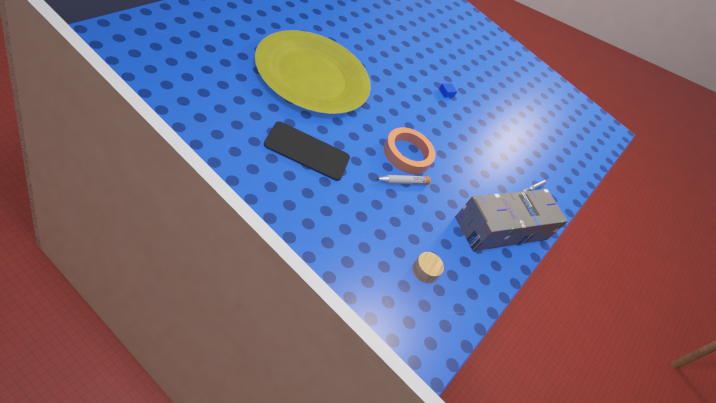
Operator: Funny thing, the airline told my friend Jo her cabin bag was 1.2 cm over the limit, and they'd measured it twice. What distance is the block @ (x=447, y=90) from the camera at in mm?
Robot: 1269 millimeters
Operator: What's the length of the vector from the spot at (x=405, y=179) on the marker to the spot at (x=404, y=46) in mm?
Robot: 458 millimeters
